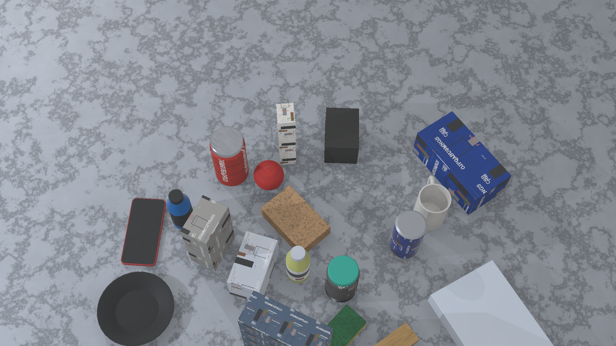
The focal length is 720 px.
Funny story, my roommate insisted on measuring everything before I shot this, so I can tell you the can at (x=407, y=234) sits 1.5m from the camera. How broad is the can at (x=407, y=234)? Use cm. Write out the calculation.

Depth ≈ 150.0 cm, as given
Opposite edges: (393, 228), (422, 240)
Size in the image = √((422 - 393)² + (240 - 228)²) = 31 px
True size = depth · size in the image / focal length = 150.0 · 31 / 720 = 6.5 cm
